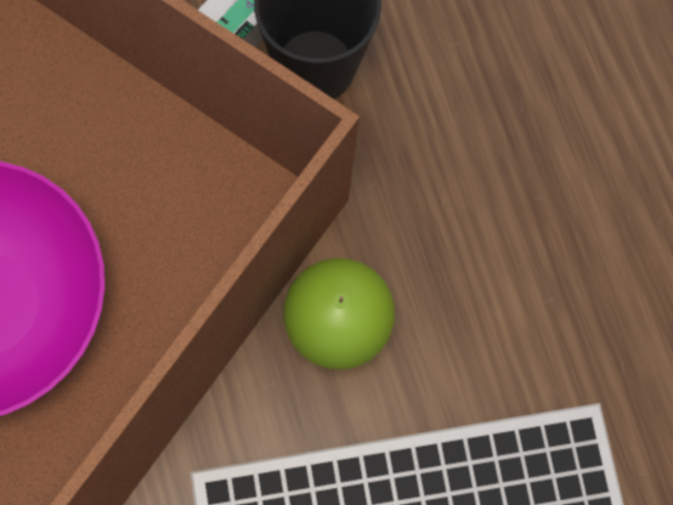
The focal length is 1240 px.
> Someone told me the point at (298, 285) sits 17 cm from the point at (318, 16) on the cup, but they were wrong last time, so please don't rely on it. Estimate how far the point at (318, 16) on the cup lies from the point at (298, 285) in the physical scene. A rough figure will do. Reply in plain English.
Somewhere around 23 cm.
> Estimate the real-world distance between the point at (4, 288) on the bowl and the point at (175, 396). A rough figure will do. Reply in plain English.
Somewhere around 19 cm.
